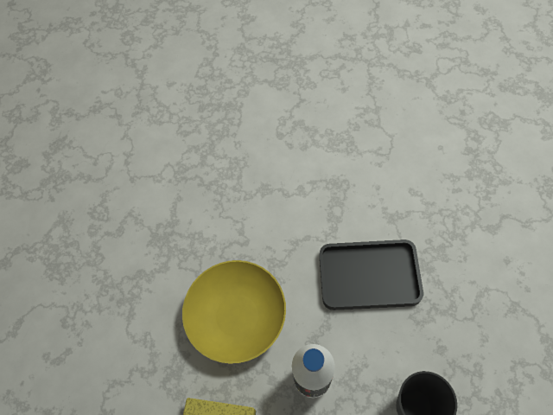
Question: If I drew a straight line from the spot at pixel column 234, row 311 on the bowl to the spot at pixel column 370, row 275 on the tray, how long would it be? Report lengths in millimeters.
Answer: 262 millimeters

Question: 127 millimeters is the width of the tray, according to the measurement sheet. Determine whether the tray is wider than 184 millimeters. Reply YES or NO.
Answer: NO

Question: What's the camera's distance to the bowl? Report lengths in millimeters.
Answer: The depth is 928 millimeters.

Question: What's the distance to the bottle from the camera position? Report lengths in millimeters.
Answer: Depth: 696 millimeters.

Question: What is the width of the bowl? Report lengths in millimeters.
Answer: 182 millimeters

